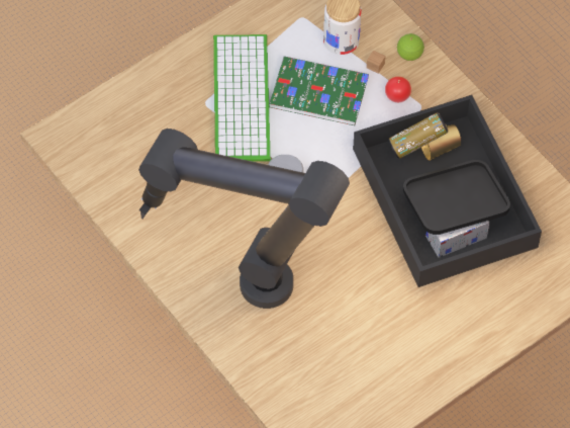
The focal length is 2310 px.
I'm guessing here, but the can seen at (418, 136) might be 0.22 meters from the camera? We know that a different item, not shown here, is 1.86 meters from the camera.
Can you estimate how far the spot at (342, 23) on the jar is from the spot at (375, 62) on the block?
approximately 0.13 meters

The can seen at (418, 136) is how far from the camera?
approximately 5.33 meters

